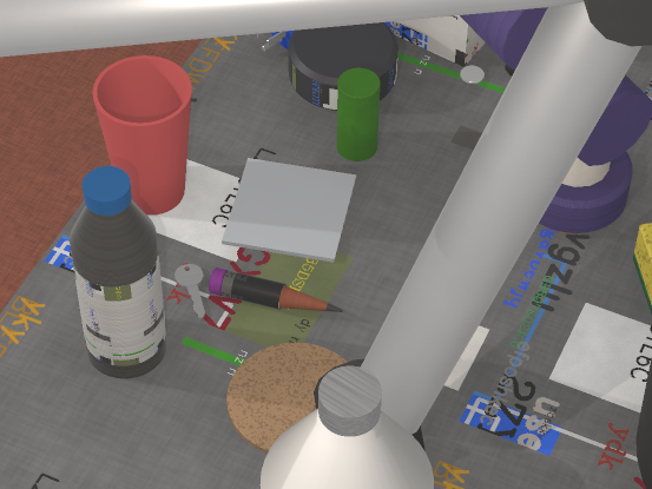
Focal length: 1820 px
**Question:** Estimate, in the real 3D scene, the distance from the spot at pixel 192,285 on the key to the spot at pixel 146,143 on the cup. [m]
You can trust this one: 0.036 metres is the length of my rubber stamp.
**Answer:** 0.107 metres

